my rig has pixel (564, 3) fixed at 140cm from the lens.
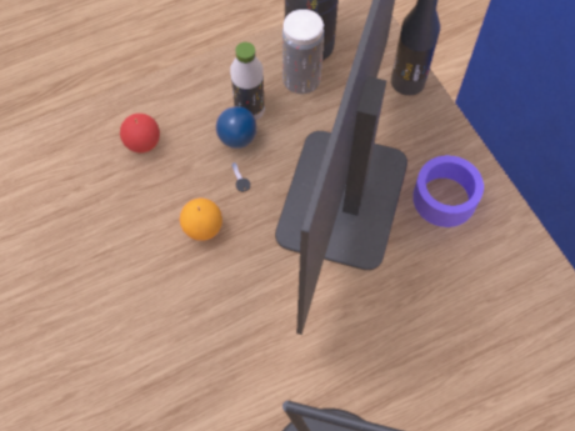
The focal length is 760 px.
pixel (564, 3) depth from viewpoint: 140cm
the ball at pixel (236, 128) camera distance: 116.6cm
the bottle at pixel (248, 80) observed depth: 114.9cm
